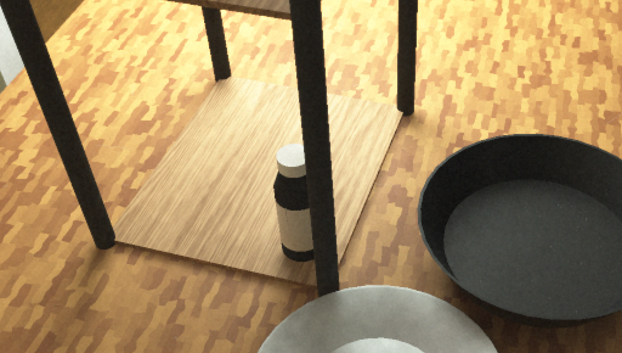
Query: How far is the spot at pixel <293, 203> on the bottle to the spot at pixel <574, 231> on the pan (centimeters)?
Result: 28.3 cm
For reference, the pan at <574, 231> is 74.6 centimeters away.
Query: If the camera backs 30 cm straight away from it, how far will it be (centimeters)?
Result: 104.6 cm
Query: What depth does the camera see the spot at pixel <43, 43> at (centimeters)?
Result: 62.7 cm
